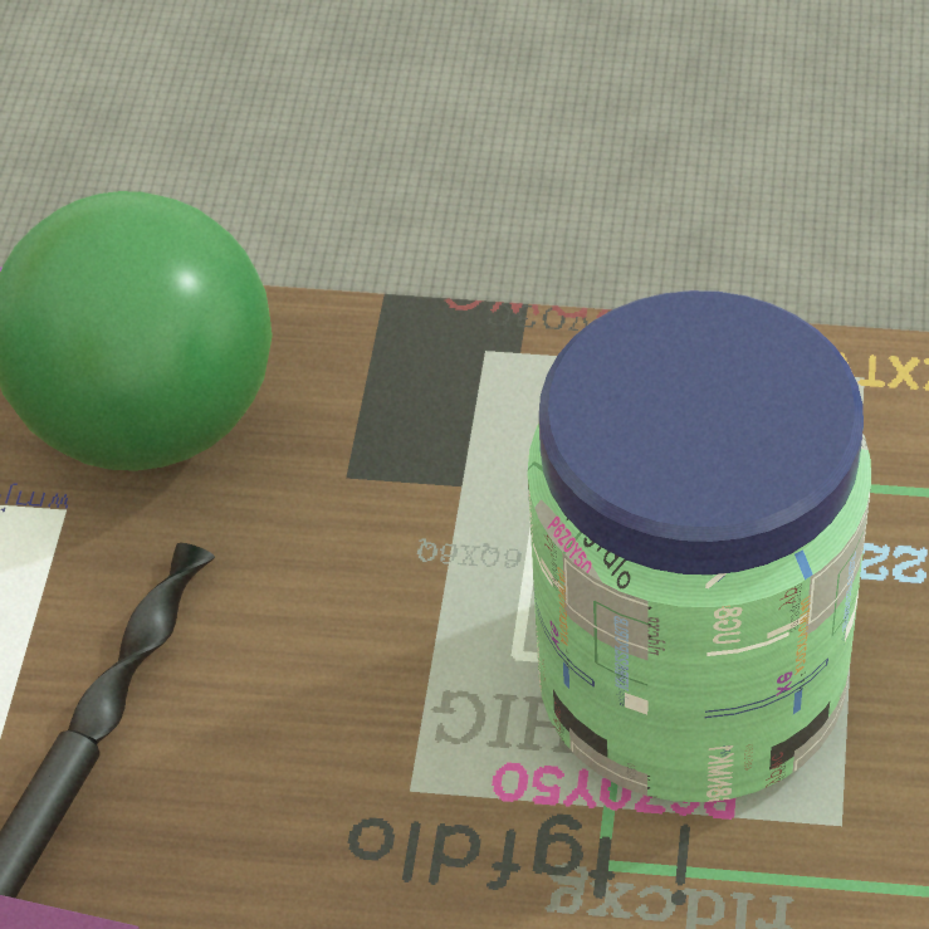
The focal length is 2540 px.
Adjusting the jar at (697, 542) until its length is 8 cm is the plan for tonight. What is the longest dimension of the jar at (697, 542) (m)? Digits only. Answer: 0.114
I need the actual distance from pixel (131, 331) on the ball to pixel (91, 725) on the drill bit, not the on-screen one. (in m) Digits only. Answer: 0.09
